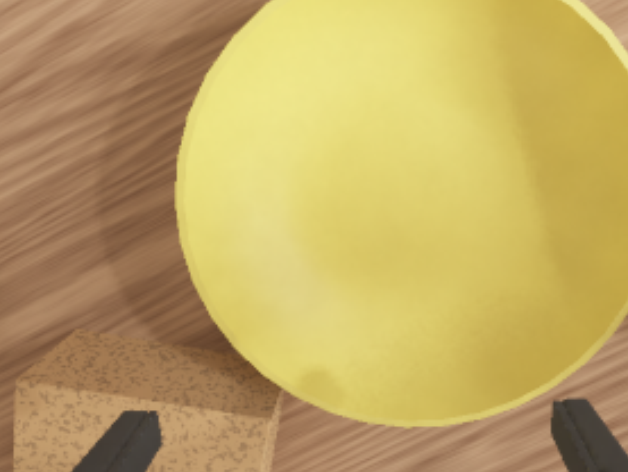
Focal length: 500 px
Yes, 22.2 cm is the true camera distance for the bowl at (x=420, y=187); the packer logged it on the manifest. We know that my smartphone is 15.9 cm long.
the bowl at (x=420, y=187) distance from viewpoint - 22.2 cm.
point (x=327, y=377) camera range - 22.6 cm.
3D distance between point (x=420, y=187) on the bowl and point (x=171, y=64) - 12.3 cm.
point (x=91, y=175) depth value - 24.5 cm.
